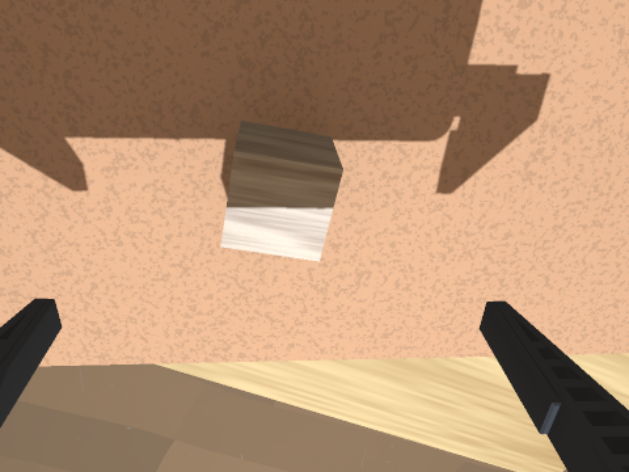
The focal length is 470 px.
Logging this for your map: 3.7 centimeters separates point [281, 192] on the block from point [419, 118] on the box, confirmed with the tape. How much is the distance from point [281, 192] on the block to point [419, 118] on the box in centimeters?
3.7 centimeters
